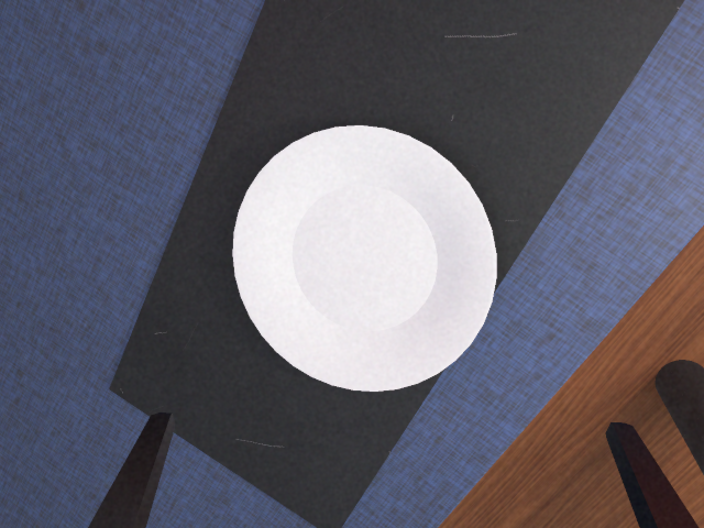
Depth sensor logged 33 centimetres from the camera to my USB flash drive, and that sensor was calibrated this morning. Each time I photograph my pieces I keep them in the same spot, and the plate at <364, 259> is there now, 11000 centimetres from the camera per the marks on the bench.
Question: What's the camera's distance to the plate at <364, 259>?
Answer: It looks closer to 45 centimetres, so I'd double-check that 11000 centimetres.

